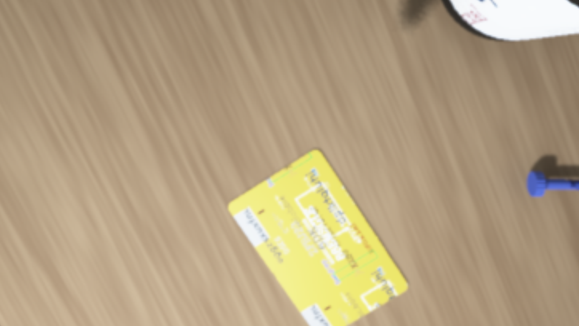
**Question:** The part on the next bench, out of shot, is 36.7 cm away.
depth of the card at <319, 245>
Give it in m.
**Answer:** Approximately 0.242 m

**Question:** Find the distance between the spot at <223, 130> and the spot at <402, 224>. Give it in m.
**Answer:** Approximately 0.1 m

